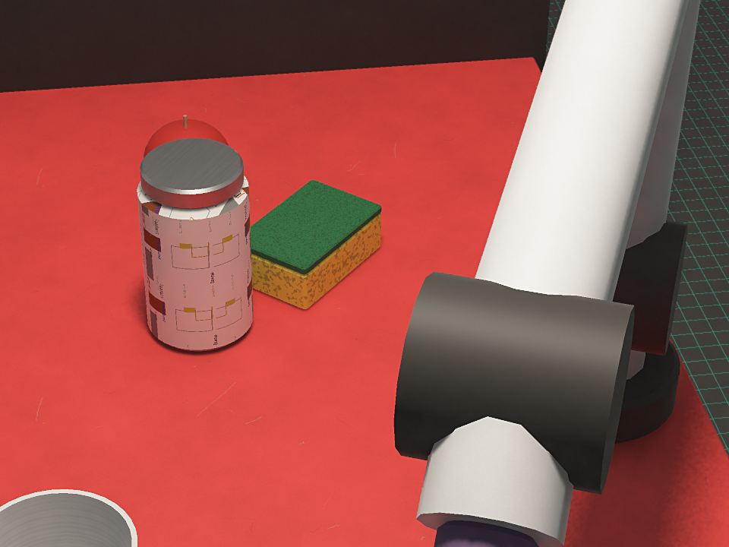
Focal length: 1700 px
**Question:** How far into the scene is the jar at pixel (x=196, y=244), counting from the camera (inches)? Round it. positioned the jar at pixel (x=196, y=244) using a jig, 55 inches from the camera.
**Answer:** 55

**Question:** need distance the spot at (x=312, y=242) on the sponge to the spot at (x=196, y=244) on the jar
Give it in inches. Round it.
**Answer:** 6

